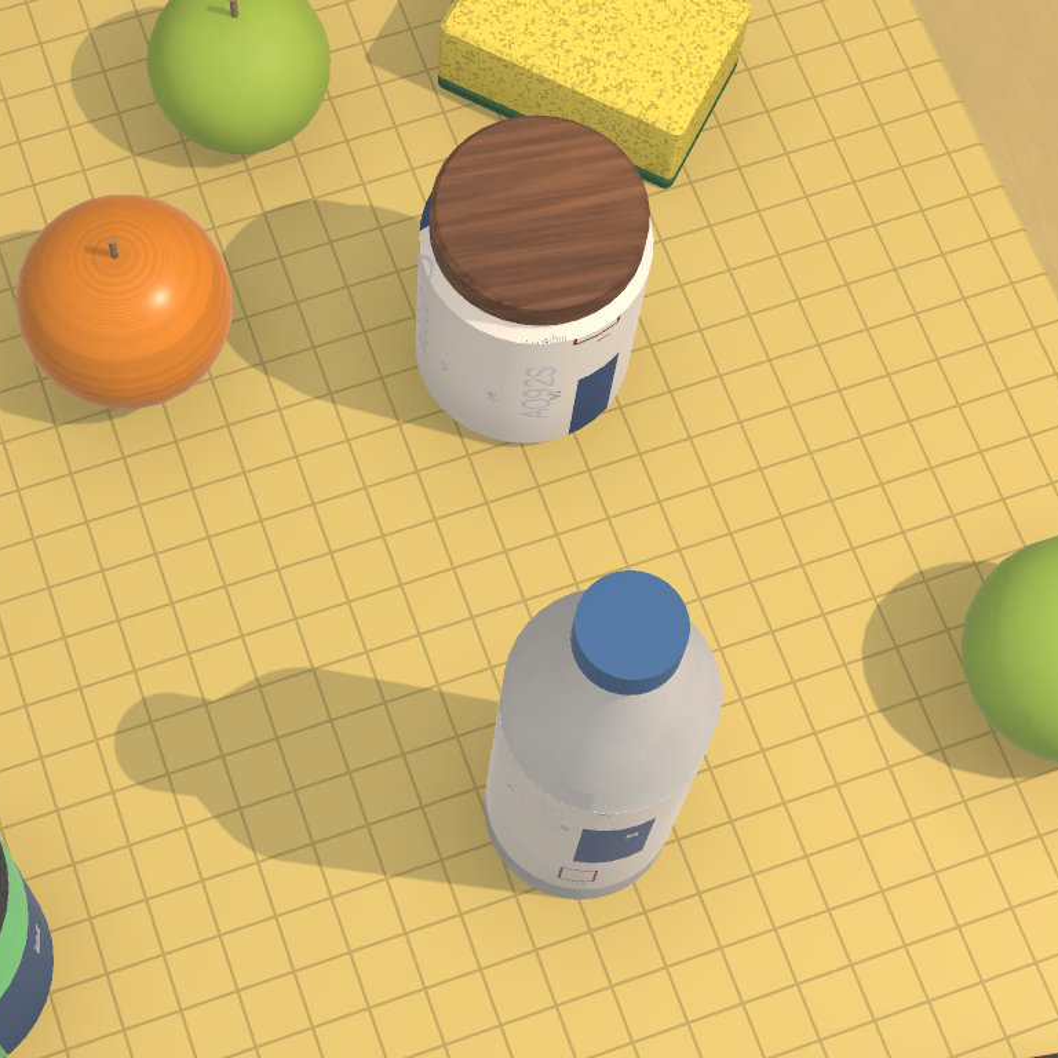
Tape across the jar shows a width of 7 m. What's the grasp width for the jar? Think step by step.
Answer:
7 m can't be right, so I'll go by the picture.
Depth ≈ 77.1 cm
Edge pixels: (417, 273), (645, 284)
Apparent size = √((645 − 417)² + (284 − 273)²) = 228 px
Focal length ≈ 2420 px
True size = depth × apparent size / focal length = 77.1 × 228 / 2420 = 7.3 cm
